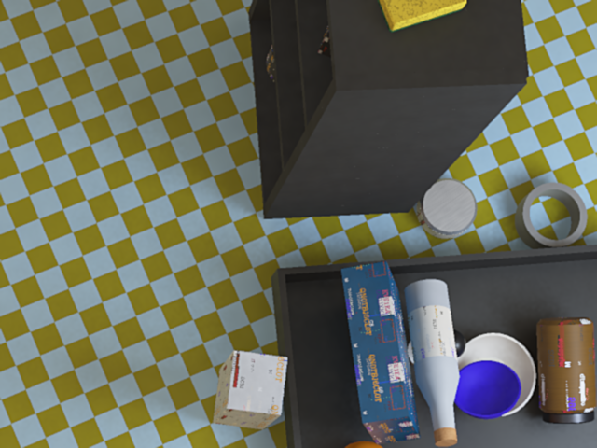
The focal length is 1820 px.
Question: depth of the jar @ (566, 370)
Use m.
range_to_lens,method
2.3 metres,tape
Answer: 2.3 metres.

